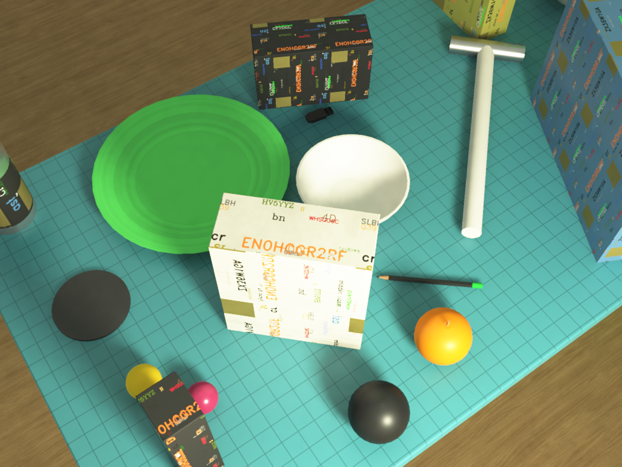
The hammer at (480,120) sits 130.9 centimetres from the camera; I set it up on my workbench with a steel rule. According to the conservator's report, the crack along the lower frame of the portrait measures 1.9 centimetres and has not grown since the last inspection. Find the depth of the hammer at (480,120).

130.9 centimetres.

